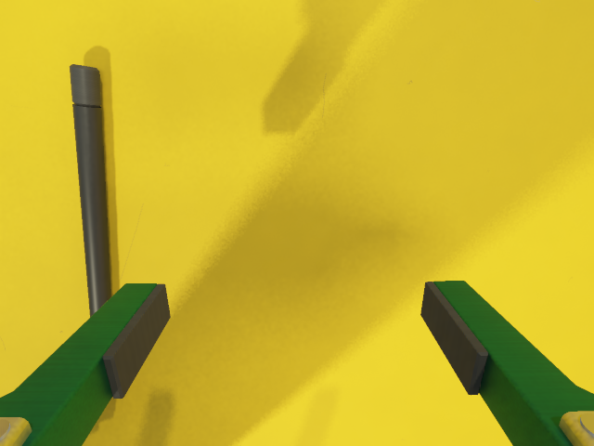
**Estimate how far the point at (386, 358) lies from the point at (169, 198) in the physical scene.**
141 mm

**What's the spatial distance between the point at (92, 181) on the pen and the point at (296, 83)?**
93 mm

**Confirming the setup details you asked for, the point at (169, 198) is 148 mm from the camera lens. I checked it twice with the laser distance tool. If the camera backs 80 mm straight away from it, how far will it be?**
228 mm

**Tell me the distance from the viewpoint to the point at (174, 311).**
170 mm

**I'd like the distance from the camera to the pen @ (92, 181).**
136 mm

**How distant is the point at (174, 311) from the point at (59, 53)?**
124 mm

